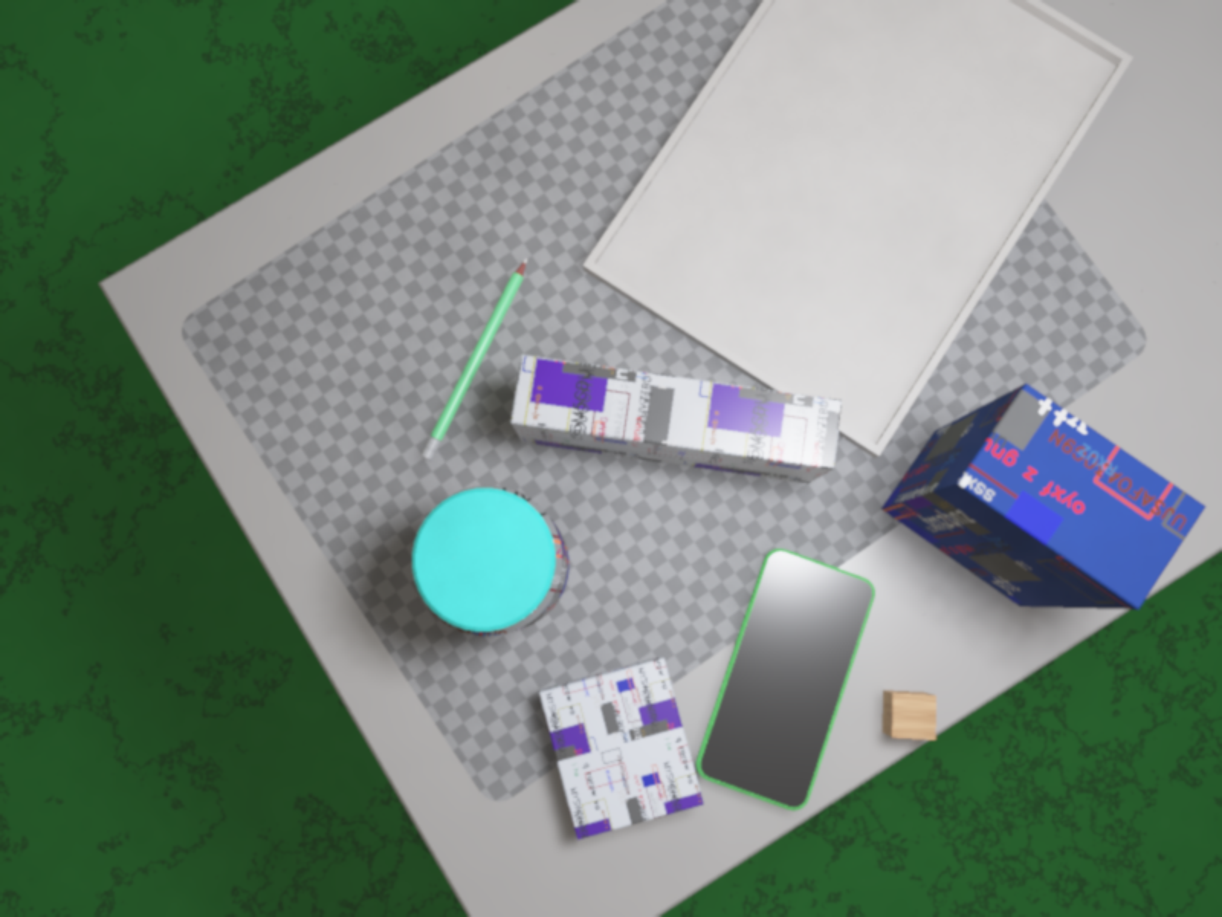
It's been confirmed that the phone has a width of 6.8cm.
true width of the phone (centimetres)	6.8
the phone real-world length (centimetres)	14.1
